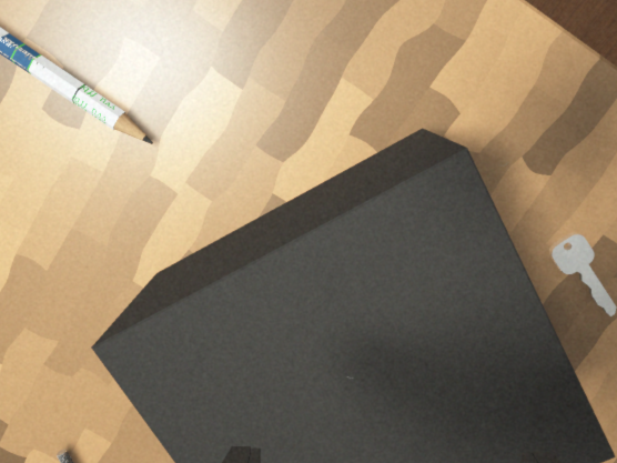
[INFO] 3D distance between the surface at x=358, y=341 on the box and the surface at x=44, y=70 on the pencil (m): 0.187
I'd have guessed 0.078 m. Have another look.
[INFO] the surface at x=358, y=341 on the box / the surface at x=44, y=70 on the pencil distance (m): 0.187
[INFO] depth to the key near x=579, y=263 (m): 0.263
